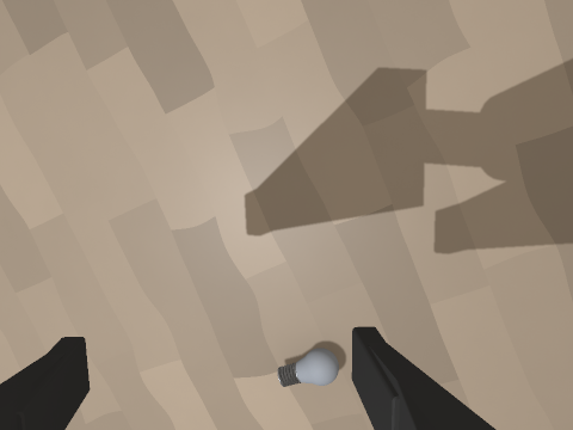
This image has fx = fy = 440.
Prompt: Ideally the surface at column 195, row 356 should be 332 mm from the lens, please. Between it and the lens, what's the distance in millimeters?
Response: approximately 282 mm

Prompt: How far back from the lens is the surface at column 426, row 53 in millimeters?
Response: approximately 219 mm

